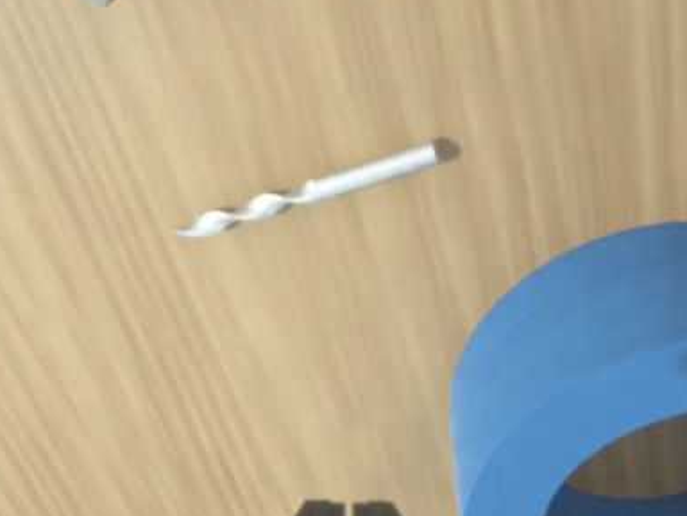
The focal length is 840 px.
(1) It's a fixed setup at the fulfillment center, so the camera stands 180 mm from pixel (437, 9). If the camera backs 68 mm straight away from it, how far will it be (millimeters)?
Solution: 248 mm
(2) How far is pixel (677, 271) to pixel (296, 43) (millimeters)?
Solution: approximately 96 mm
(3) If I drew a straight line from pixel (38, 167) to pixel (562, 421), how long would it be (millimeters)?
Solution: approximately 134 mm
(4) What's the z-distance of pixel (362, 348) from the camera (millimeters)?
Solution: approximately 224 mm
